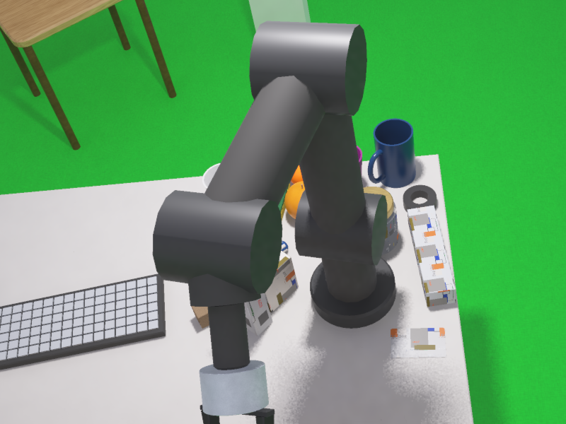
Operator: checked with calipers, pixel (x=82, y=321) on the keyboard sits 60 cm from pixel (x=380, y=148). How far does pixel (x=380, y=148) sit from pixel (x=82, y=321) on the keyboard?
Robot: 60 cm.
